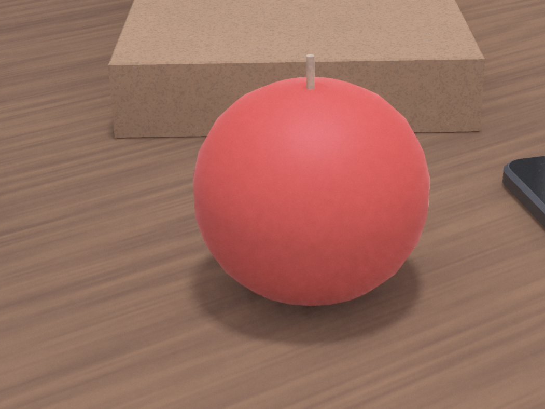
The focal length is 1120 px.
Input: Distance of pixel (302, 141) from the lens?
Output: Approx. 32 cm
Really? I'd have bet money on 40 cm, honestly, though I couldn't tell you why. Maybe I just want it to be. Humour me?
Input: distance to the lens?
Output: Approx. 32 cm
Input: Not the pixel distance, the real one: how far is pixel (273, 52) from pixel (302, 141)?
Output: Approx. 16 cm
